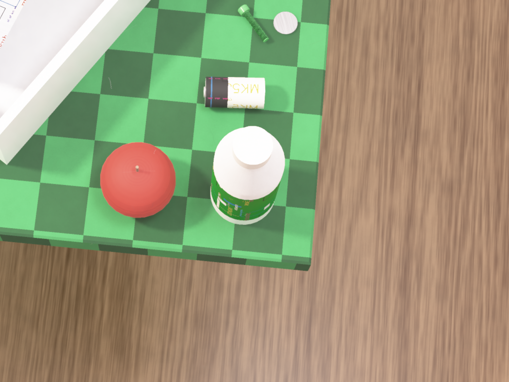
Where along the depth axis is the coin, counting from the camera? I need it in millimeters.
1190 mm.
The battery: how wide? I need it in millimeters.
25 mm.
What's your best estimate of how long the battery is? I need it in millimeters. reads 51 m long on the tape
Roughly 51 mm. The 51 m figure must have the wrong number or unit.
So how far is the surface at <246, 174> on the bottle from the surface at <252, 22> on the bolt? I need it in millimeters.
200 mm.
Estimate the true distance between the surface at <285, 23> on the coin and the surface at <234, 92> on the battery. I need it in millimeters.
88 mm.
